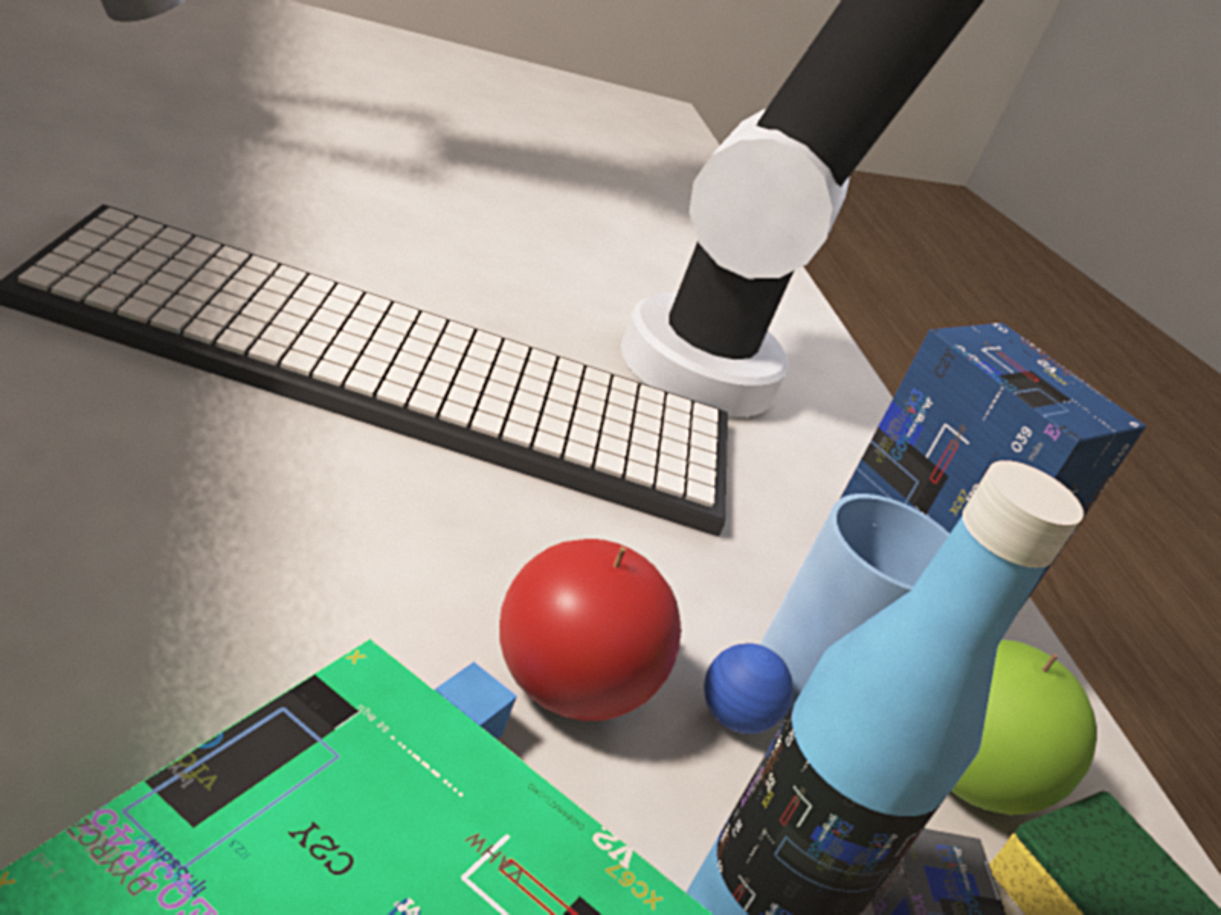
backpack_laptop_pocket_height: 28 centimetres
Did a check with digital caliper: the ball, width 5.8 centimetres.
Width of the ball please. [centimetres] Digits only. 5.8
